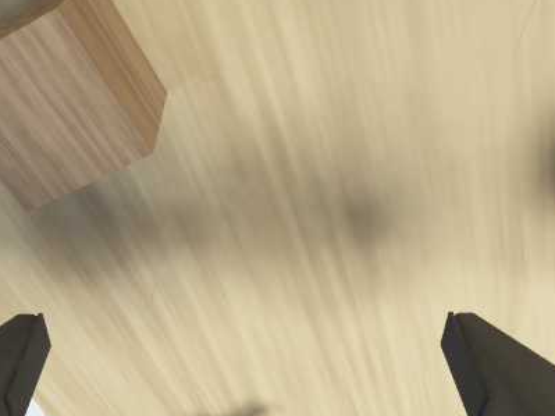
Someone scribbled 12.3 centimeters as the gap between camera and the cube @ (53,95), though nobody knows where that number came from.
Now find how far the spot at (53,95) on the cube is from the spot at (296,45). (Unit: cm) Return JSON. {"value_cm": 5.2}
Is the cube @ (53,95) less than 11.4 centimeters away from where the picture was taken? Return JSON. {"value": true}
